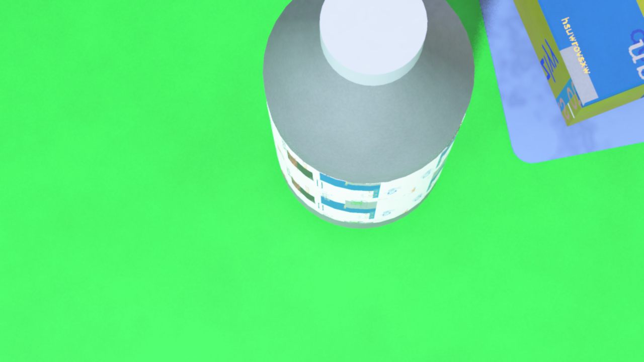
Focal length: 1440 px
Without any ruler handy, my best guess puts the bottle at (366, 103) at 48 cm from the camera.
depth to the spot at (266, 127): 57.8 cm
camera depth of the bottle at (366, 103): 42.5 cm
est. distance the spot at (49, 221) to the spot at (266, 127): 9.4 cm
